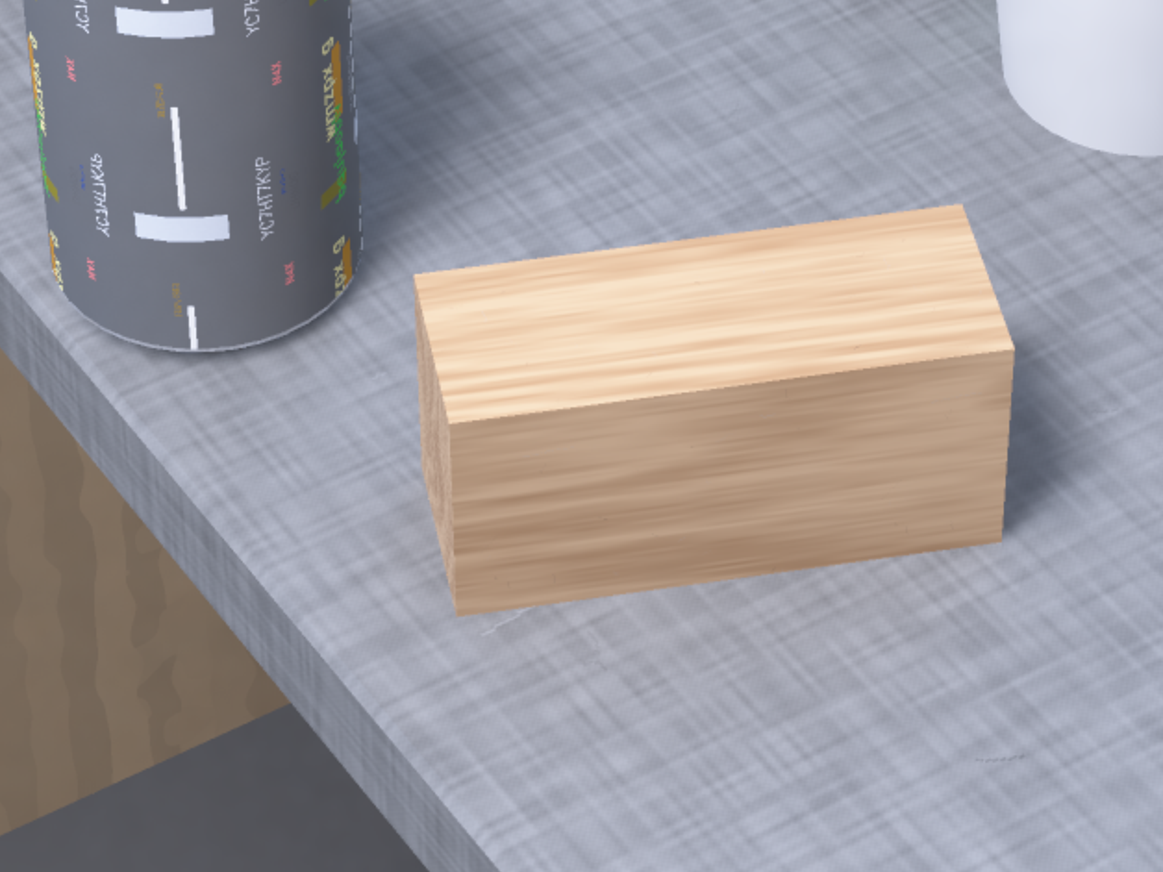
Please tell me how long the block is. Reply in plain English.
The span of the block along its longest direction is 119 mm.

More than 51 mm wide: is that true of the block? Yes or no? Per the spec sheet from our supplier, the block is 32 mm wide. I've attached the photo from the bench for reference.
No

